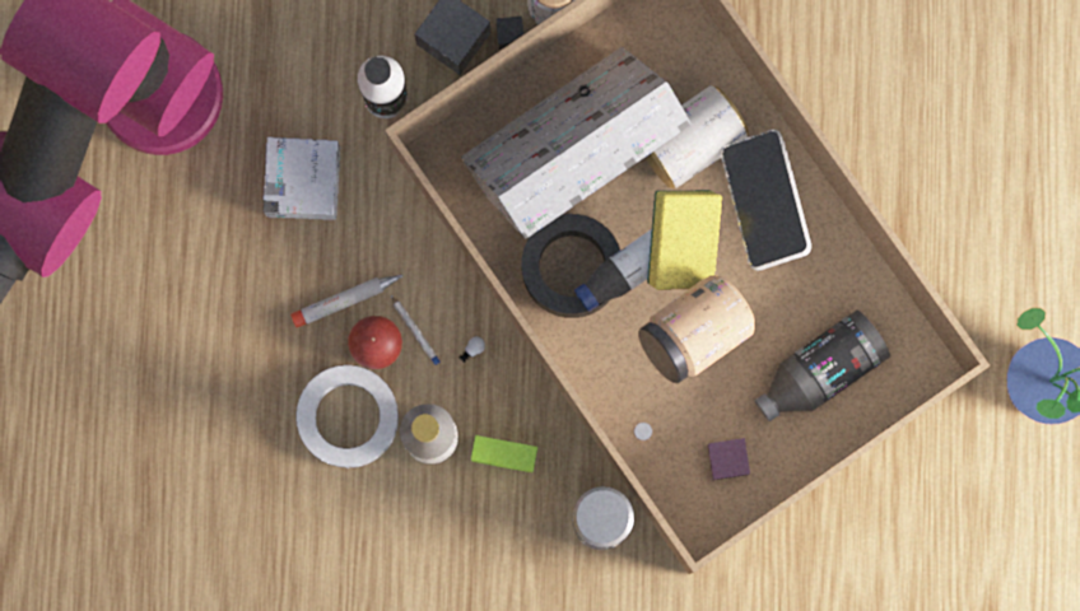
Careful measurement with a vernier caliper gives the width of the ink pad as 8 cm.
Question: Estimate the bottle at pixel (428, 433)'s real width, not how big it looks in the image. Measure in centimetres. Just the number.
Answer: 7

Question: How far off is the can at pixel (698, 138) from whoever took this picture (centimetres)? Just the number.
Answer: 323

